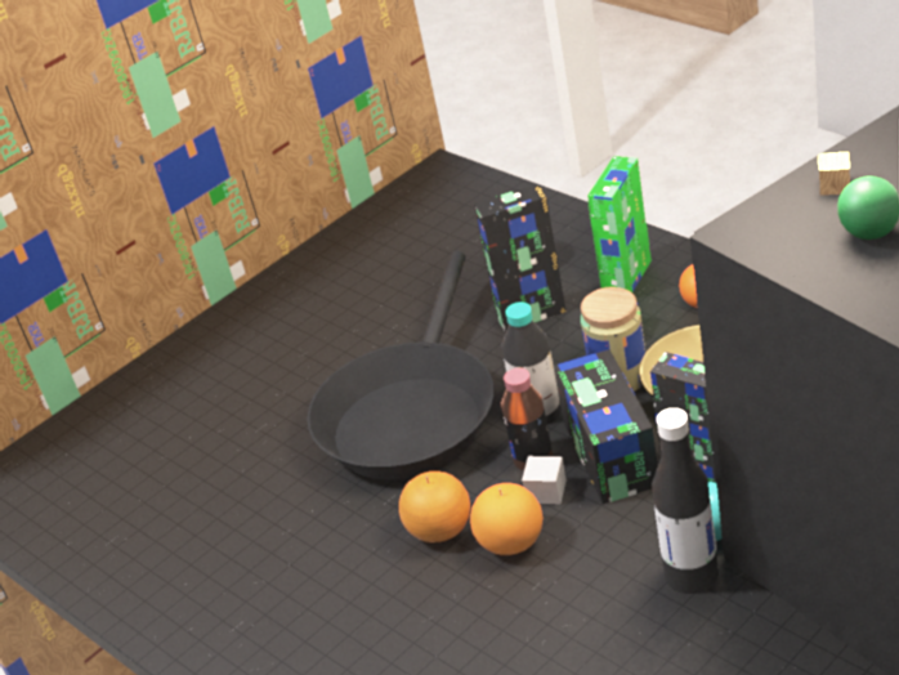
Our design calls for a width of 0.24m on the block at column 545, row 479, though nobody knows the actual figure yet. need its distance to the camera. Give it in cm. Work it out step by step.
Real size ≈ 4.9 cm
Endpoints: (523, 480), (564, 480)
Size in pixels = 564 - 523 = 41 px
Focal length ≈ 1590 px
Distance = focal length · real size / size in pixels = 1590 · 4.9 / 41 = 190.0 cm
